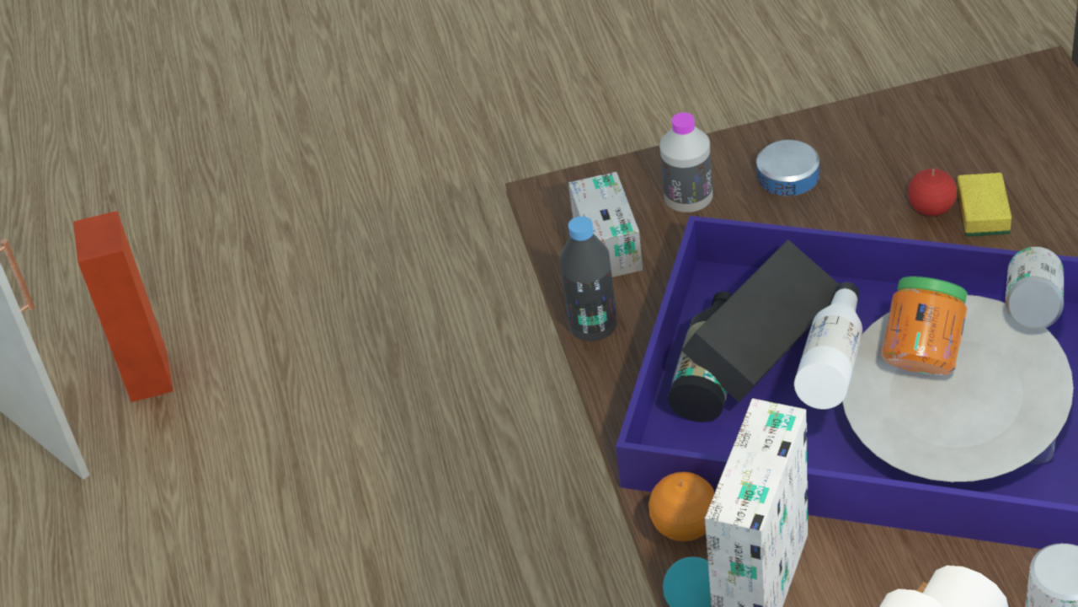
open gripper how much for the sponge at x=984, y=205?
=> It measures about 0.06 m.
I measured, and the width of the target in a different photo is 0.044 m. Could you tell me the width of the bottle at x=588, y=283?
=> About 0.06 m.
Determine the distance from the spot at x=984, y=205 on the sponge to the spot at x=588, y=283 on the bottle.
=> Straight line: 0.55 m.
